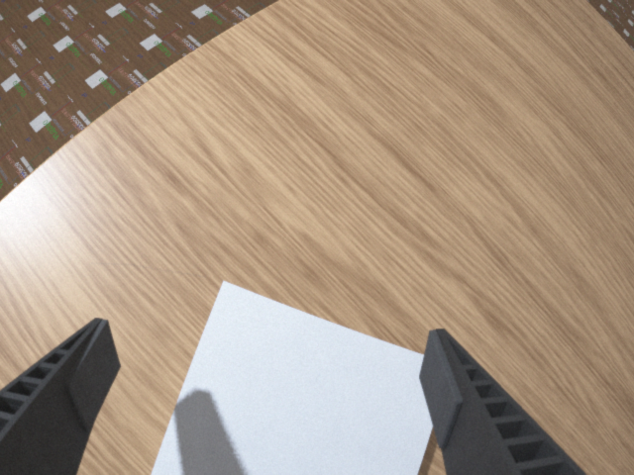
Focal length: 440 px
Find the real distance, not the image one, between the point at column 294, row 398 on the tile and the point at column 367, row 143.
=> I'd say 11.7 centimeters.
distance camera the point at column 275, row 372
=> 15.2 centimeters or so.
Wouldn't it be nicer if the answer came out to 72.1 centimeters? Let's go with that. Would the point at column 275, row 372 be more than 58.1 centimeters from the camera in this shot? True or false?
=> False.
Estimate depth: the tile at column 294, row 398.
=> 15.1 centimeters from the camera.
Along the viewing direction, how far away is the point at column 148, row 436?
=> The camera is 14.1 centimeters from the point at column 148, row 436.
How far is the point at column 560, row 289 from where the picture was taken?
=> 20.3 centimeters from the camera.
